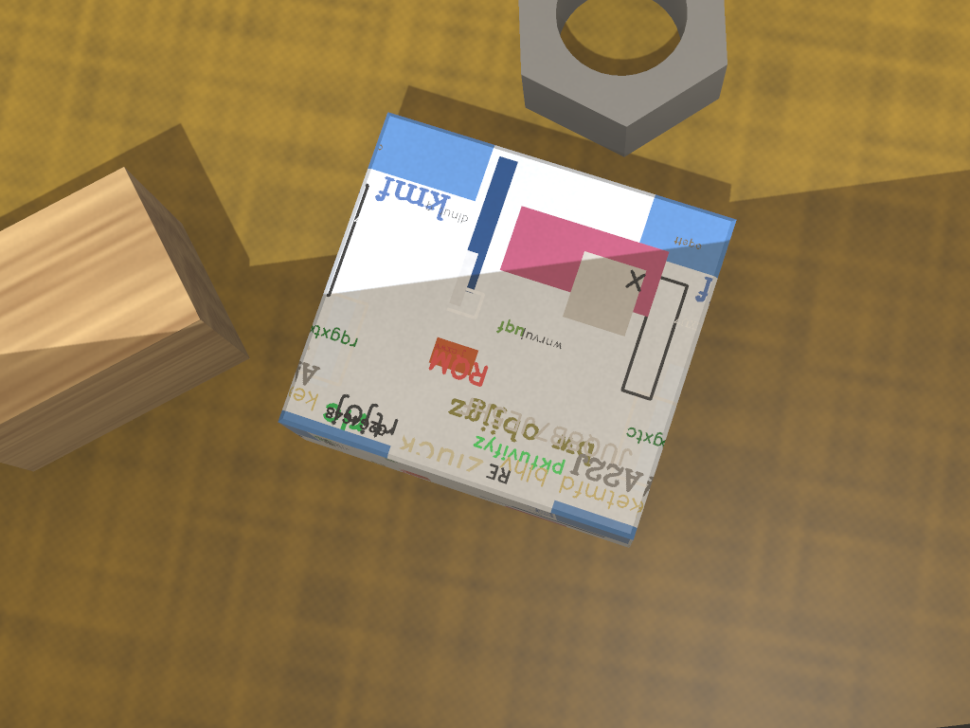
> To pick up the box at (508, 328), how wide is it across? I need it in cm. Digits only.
6.5
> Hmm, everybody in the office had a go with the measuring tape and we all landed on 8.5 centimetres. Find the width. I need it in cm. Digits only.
8.5
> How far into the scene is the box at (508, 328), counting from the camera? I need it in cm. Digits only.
37.8
